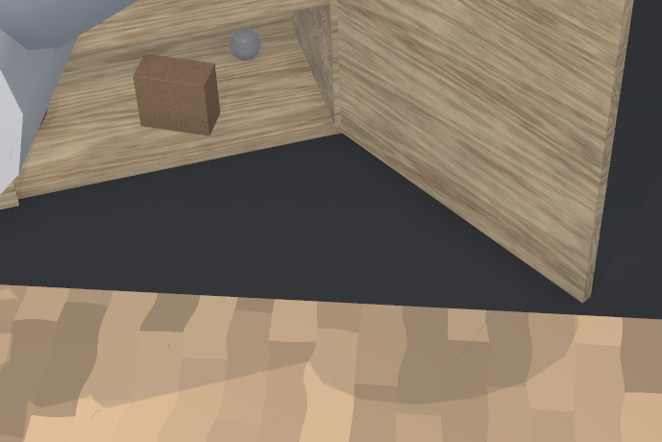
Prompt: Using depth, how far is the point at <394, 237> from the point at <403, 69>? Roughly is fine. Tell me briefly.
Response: Roughly 20 cm.

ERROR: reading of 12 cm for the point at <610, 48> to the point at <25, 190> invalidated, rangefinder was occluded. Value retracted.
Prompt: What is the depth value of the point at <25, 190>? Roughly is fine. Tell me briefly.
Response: 181 cm or so.

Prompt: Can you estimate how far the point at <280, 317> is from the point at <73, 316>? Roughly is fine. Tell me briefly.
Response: The distance is about 11 cm.

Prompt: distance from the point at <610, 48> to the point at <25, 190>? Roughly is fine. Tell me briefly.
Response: About 77 cm apart.

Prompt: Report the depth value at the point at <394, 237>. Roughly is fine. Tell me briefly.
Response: 175 cm, roughly.

